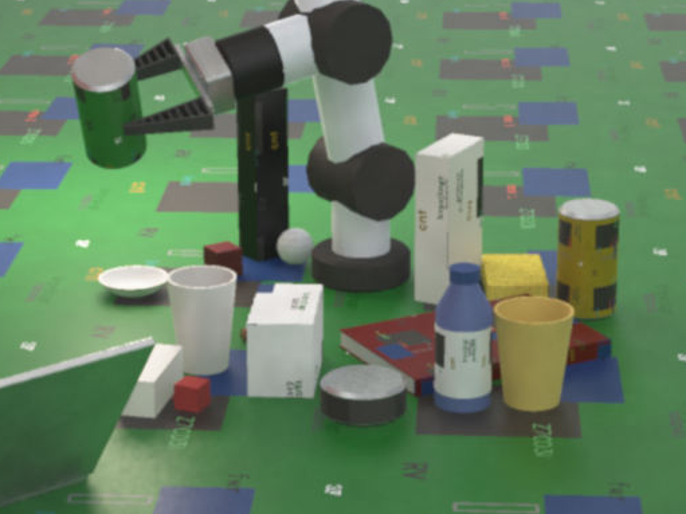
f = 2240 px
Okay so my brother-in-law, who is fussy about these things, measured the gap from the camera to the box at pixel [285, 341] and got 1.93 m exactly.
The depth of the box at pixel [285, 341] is 1.93 m.
